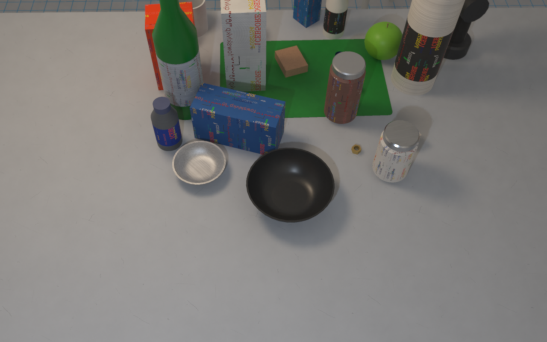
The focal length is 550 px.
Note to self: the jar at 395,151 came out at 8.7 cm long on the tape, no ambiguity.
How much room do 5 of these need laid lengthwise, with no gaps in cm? 43.5 cm.
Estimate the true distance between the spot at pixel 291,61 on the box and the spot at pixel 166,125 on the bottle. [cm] Approx. 23.9 cm.
